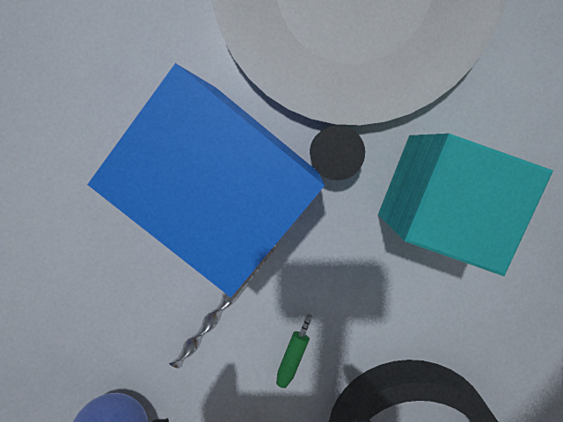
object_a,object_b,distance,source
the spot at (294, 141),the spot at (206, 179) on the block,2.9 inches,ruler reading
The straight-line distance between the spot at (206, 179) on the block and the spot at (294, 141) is 2.9 inches.
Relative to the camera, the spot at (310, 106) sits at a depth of 7.6 inches.
